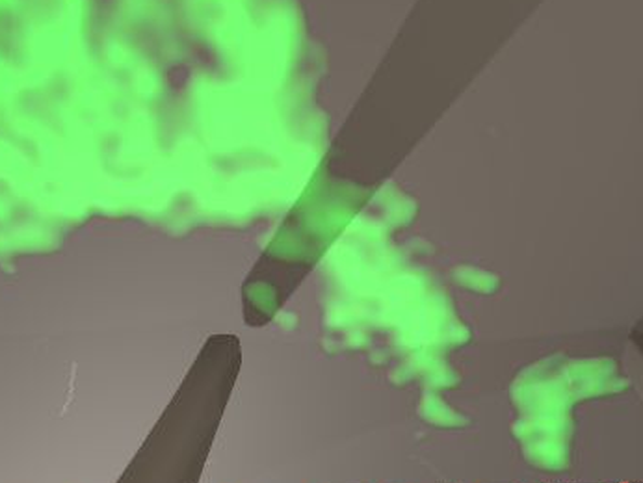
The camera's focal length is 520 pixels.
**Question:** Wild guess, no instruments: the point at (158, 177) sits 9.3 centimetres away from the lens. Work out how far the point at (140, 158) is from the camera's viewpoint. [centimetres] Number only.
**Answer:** 10.7

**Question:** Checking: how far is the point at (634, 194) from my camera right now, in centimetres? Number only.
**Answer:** 9.3

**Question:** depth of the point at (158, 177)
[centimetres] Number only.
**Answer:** 10.8

